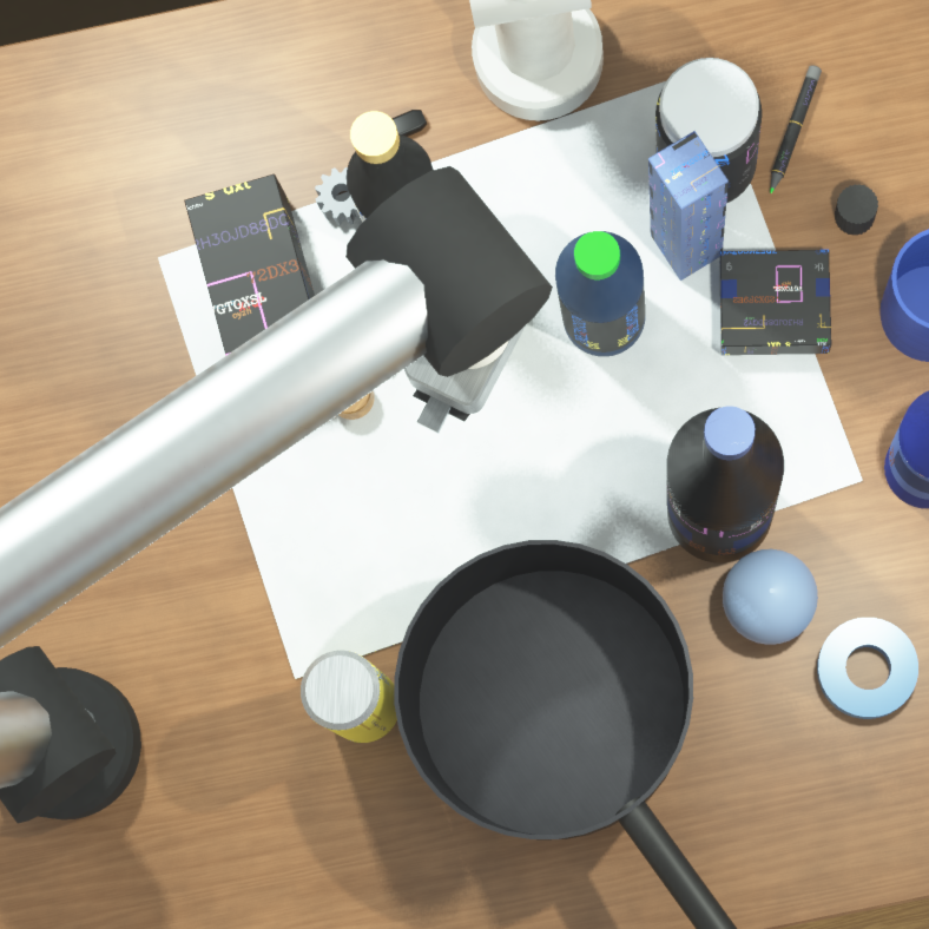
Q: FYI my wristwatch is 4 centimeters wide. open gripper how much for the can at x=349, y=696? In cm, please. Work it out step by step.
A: Depth ~ 162.2 cm
Opposite edges: (332, 731), (368, 662)
Size in the image = sqrt((368 - 332)**2 + (731 - 662)**2) = 78 px
Focal length ~ 2450 px
True size = depth * size in the image / focal length = 162.2 * 78 / 2450 = 5.2 cm
